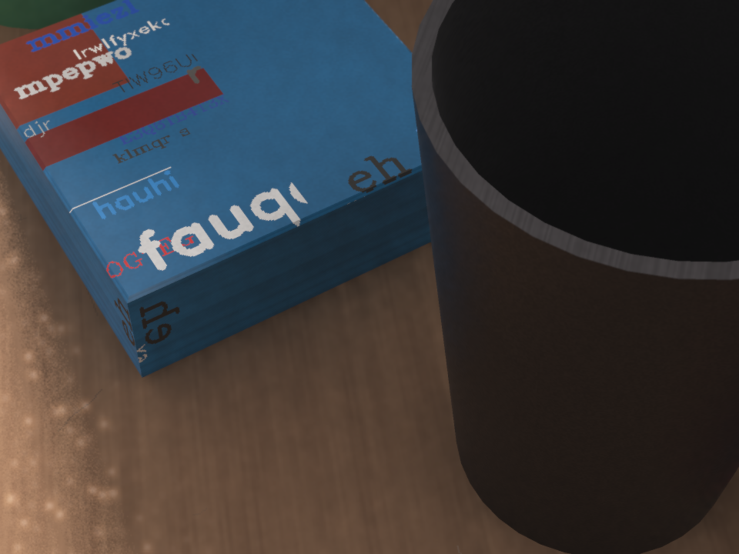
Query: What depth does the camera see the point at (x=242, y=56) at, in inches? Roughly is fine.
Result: Around 13 inches.
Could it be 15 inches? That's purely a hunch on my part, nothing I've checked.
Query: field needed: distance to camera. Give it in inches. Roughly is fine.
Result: Close to 13 inches.
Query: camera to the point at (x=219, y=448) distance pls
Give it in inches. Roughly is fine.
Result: 12 inches or so.
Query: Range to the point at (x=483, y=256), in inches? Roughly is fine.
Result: It's 8 inches away.
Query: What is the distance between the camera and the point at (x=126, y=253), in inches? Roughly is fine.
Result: The camera is 11 inches from the point at (x=126, y=253).
